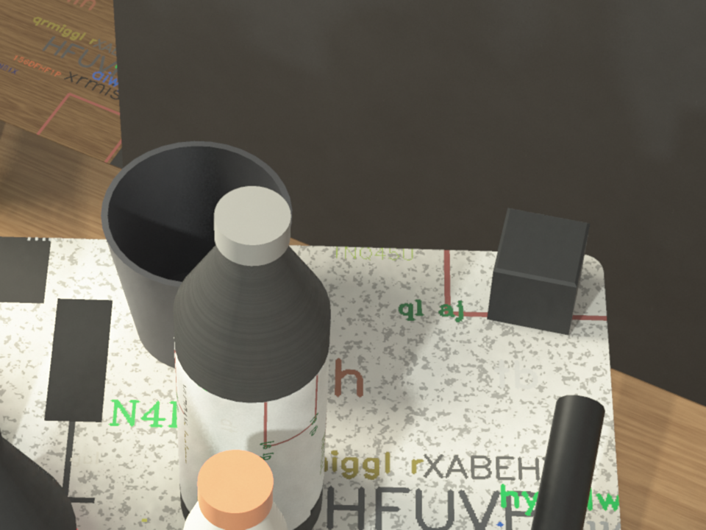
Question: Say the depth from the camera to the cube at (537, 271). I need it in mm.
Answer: 1150

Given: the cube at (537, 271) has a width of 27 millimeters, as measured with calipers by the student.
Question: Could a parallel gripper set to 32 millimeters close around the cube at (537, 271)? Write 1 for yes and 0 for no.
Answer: 1

